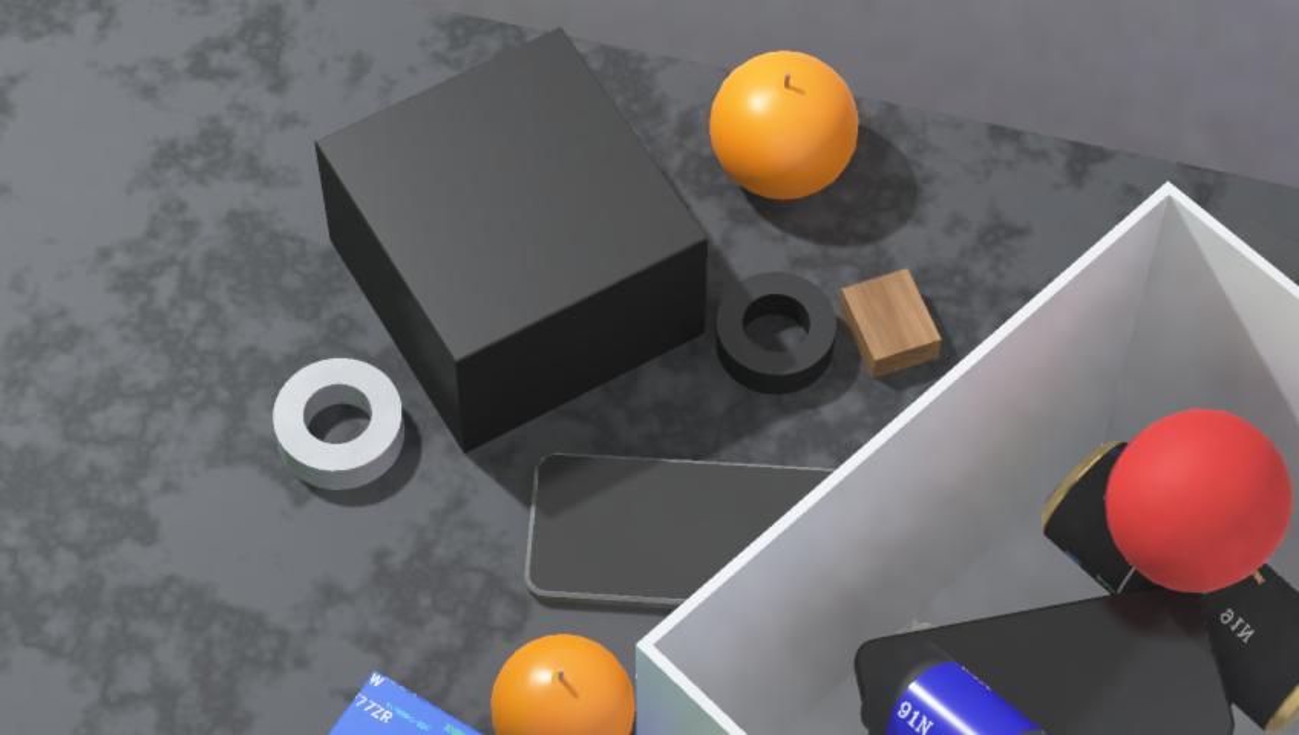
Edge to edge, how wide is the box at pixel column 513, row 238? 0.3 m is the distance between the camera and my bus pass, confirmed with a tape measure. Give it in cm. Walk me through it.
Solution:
Distance from the camera ≈ 147.7 cm
Edge pixels: (373, 305), (655, 164)
Size in the image = sqrt((655 - 373)^2 + (305 - 164)^2) = 315 px
Focal length ≈ 3180 px
Real size = distance from the camera * size in the image / focal length = 147.7 * 315 / 3180 = 14.6 cm
